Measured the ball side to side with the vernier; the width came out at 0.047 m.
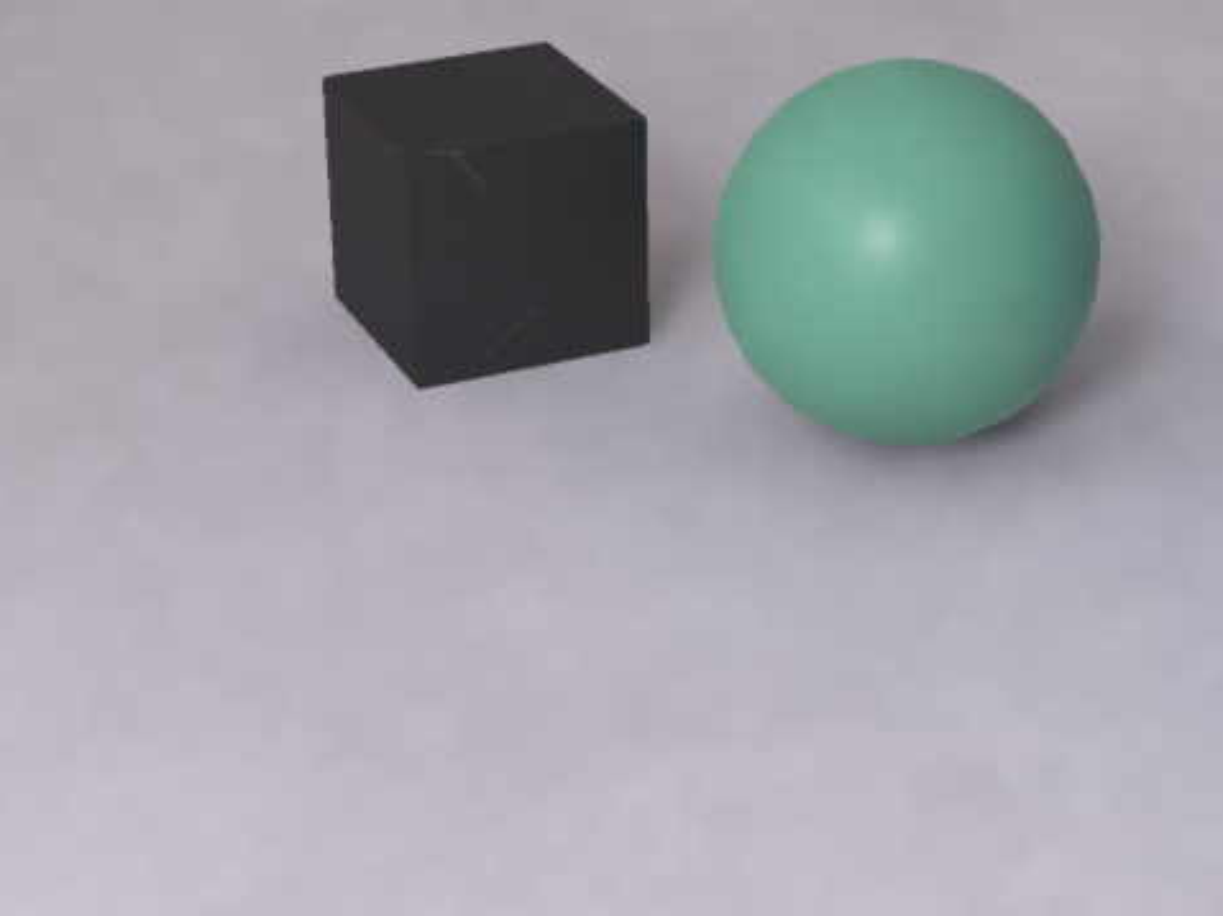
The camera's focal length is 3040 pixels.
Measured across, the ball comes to 0.047 m.
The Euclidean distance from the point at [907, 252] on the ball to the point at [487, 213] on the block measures 0.066 m.
